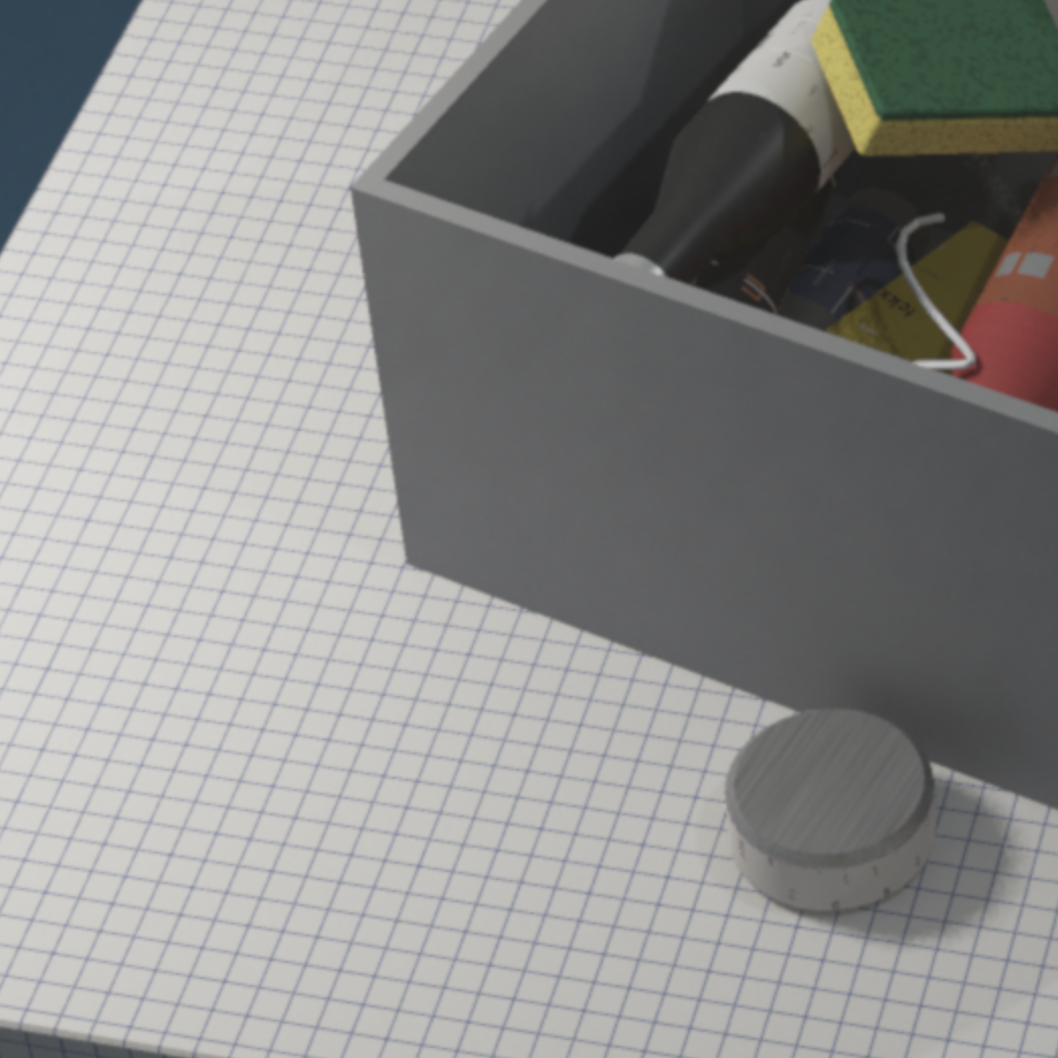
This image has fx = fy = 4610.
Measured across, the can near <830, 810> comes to 0.08 metres.
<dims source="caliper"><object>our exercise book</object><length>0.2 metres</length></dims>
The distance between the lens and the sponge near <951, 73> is 1.94 metres.
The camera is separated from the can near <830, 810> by 1.85 metres.
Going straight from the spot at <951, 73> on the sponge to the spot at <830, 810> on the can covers 0.32 metres.
